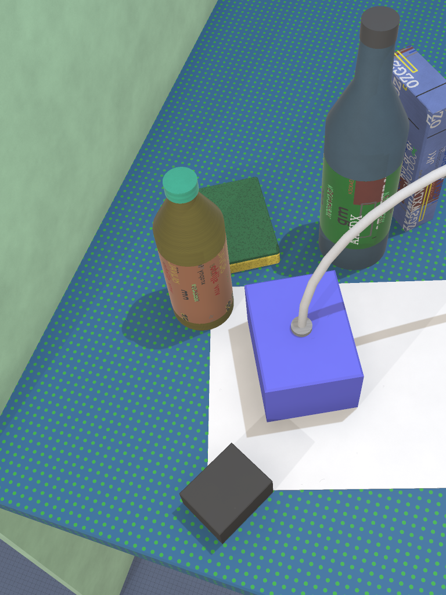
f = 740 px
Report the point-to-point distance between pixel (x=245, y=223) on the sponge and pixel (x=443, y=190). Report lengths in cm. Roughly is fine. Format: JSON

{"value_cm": 24}

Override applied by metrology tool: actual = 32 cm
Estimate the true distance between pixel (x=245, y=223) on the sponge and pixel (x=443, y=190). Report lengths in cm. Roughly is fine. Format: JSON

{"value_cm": 32}

